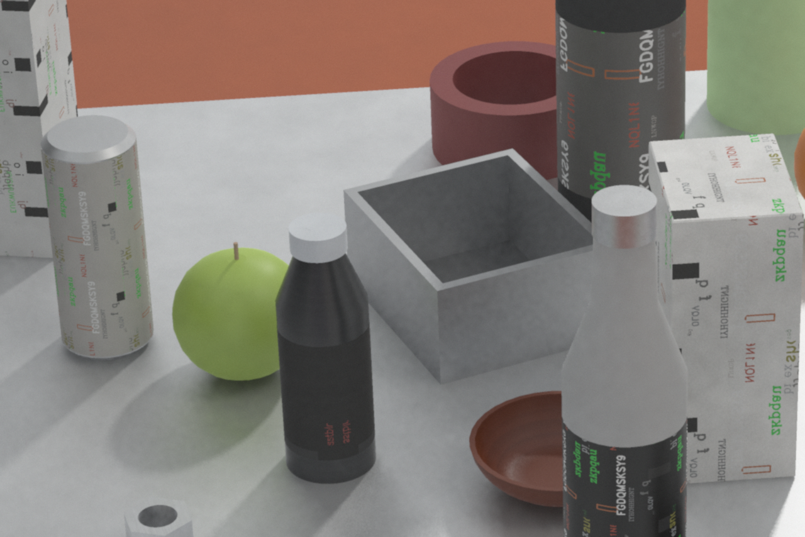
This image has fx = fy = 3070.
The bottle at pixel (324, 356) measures 0.05 m across.
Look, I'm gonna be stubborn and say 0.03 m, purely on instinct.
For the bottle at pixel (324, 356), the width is 0.05 m.
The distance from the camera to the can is 1.71 m.
